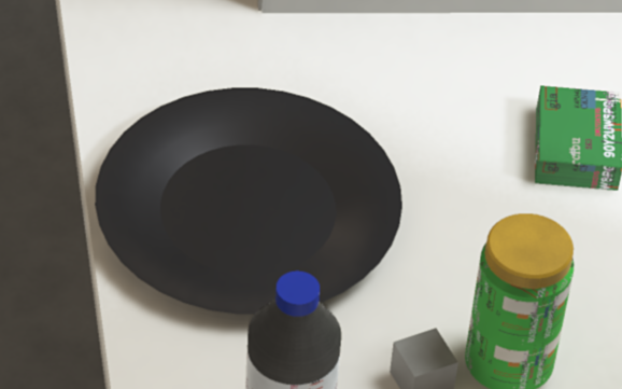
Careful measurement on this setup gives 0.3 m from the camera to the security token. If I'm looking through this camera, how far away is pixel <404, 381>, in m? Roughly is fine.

1.8 m

